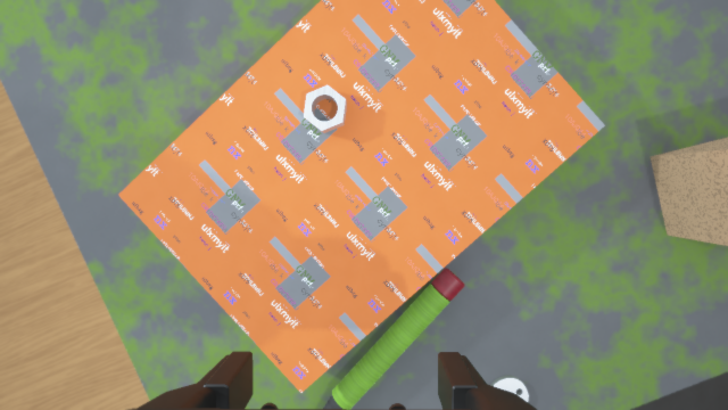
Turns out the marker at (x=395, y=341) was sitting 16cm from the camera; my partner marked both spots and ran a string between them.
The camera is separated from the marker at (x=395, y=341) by 16cm.
